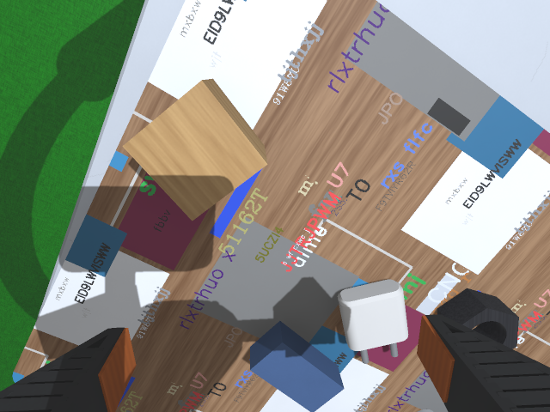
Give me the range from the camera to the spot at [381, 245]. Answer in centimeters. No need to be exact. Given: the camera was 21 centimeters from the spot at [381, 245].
Seen from the camera, the spot at [381, 245] lies at a depth of 21 centimeters.

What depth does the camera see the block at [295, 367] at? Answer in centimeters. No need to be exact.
The depth of the block at [295, 367] is 21 centimeters.

